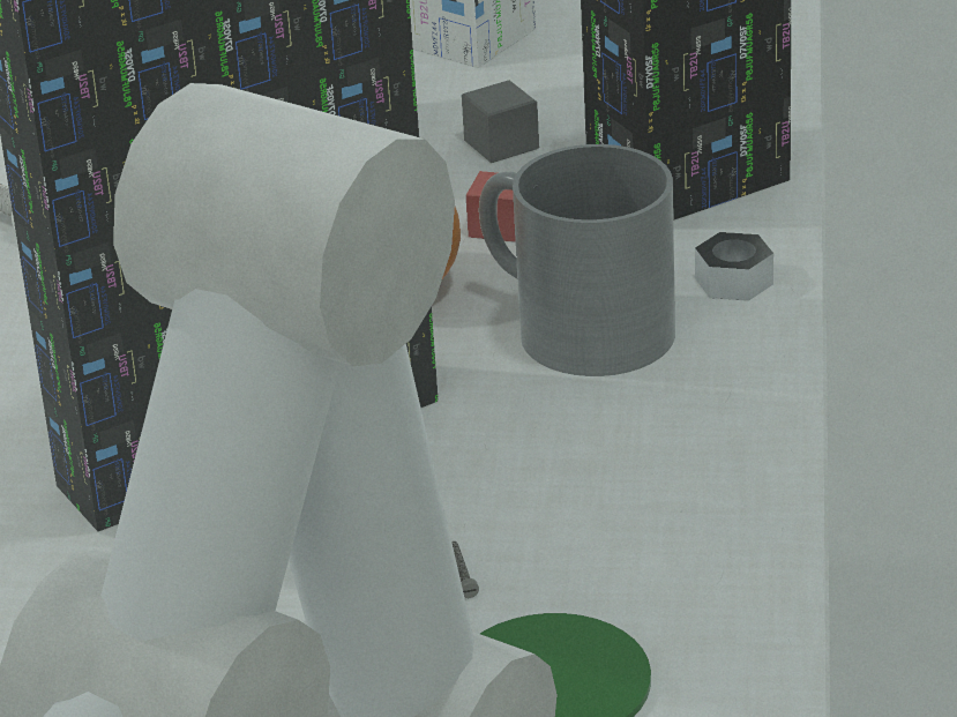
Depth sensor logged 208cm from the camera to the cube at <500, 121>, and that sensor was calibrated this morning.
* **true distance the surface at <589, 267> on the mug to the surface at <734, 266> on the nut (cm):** 14
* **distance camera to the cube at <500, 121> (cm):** 208
